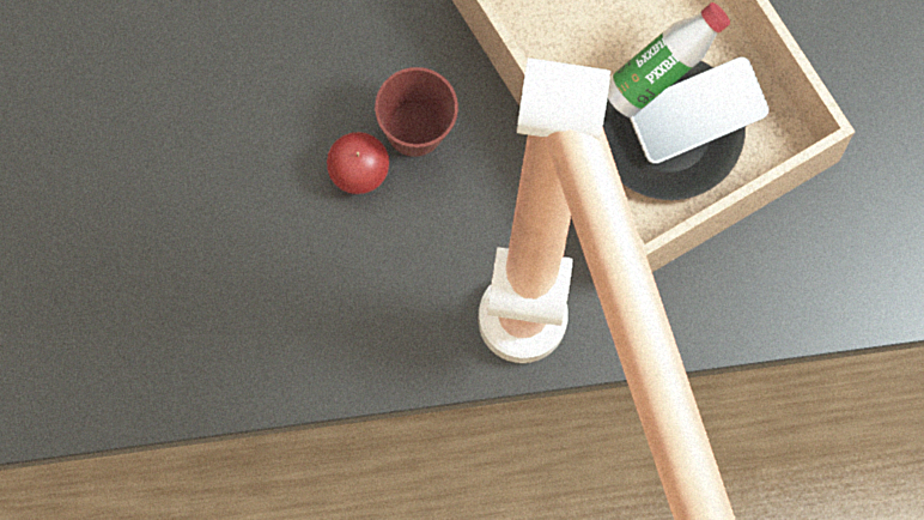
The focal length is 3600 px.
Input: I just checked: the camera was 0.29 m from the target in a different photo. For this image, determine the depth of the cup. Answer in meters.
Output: The distance from the camera to the cup is 3.84 m.
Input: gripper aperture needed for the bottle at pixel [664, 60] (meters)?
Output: The true width of the bottle at pixel [664, 60] is 0.05 m.
